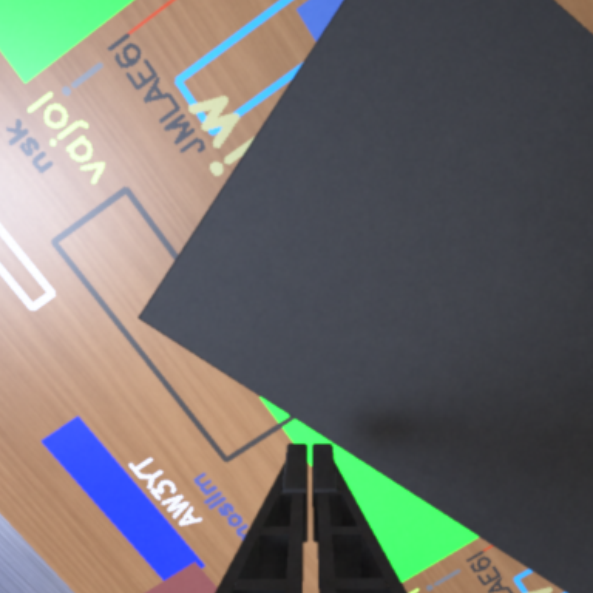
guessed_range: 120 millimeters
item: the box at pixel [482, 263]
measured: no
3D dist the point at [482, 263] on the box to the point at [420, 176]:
30 millimeters
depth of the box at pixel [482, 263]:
133 millimeters
